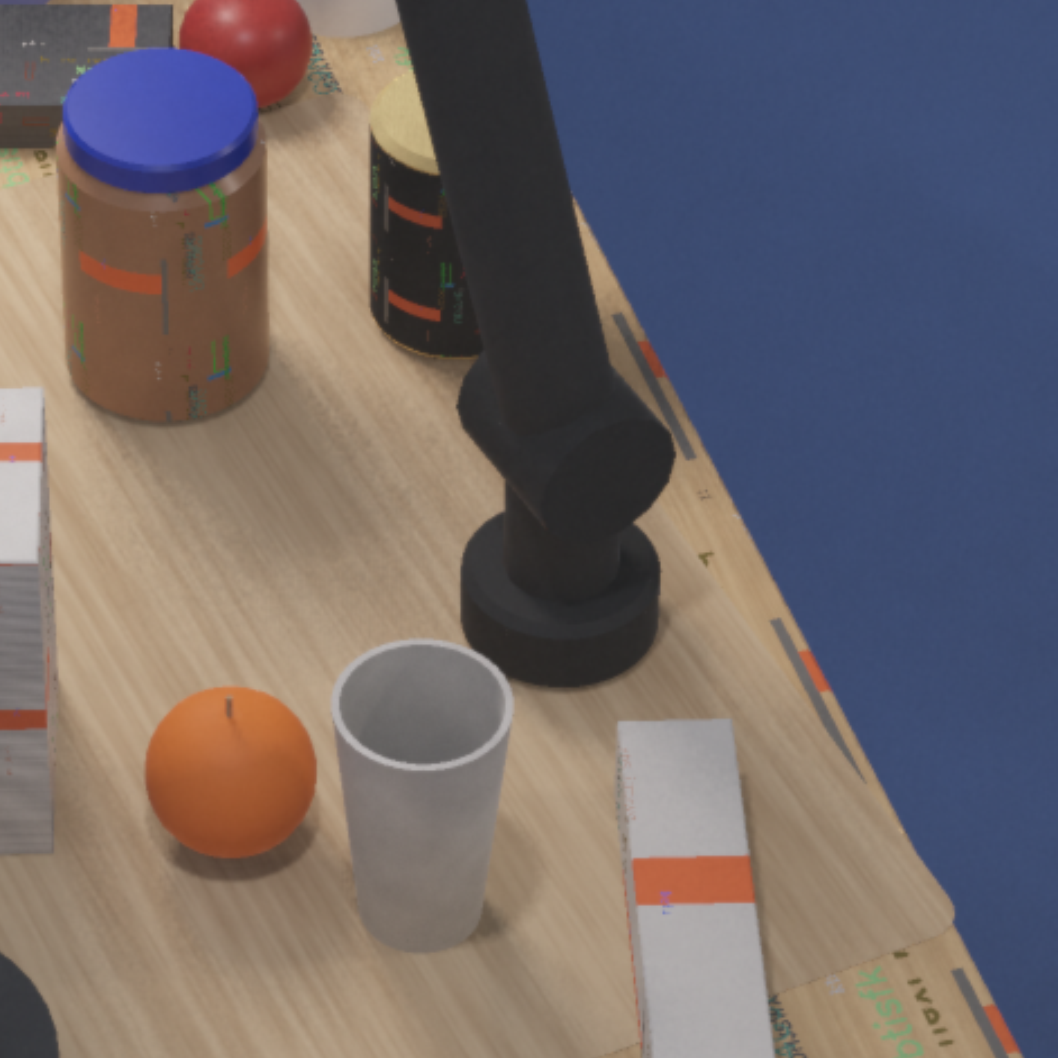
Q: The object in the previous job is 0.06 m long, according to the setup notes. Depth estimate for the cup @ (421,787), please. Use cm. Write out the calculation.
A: True size ≈ 12.0 cm
Opposite edges: (422, 641), (422, 951)
Size in pixels = 951 − 641 = 310 px
Focal length ≈ 5310 px
Depth = focal length × true size ÷ size in pixels = 5310 × 12.0 ÷ 310 = 205.5 cm
